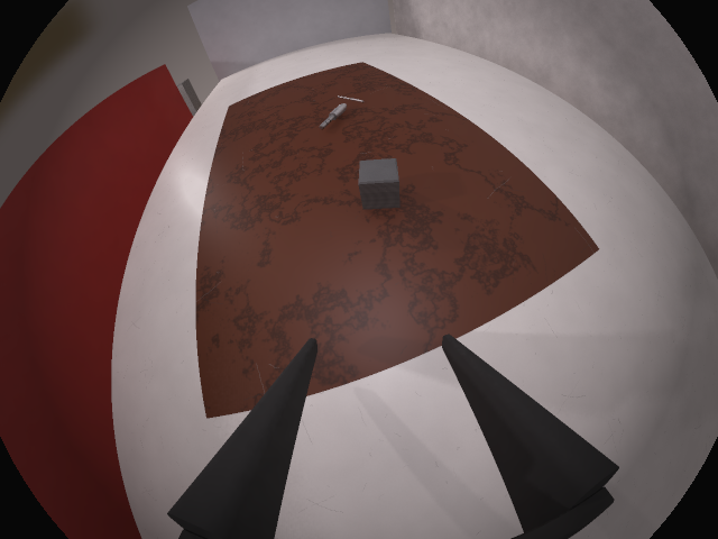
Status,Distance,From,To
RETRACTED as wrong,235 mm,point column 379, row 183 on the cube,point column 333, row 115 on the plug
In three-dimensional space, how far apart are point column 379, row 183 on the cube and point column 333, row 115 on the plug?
about 175 mm
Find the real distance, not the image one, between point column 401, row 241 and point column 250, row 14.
about 1141 mm
